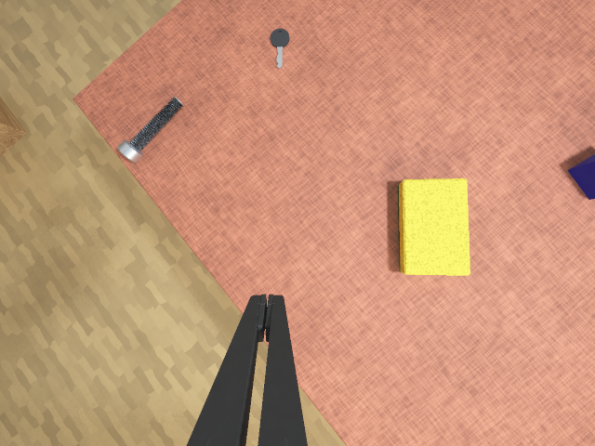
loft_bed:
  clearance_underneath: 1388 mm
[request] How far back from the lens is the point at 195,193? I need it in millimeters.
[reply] ~451 mm
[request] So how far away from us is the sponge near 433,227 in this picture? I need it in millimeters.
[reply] ~381 mm
